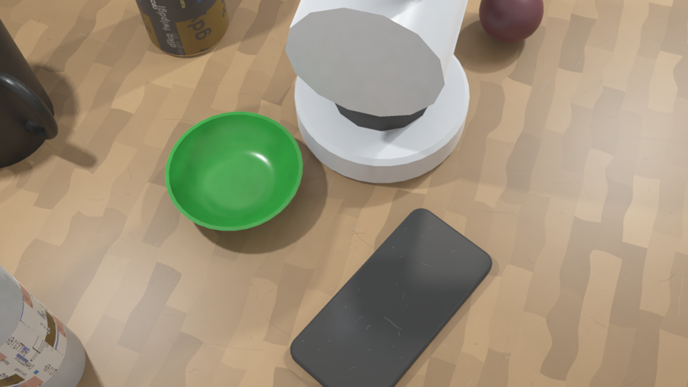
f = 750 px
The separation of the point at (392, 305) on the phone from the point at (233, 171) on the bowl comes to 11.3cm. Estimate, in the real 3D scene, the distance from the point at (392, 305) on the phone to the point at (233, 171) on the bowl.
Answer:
11.3cm
